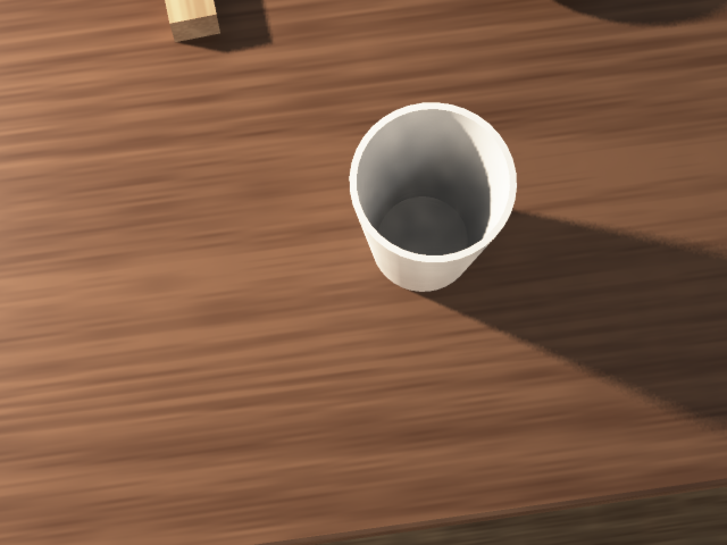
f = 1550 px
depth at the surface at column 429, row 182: 0.752 meters.
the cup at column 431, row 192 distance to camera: 0.763 meters.
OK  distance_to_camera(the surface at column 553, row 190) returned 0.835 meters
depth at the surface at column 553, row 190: 0.835 meters.
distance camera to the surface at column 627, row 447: 0.802 meters.
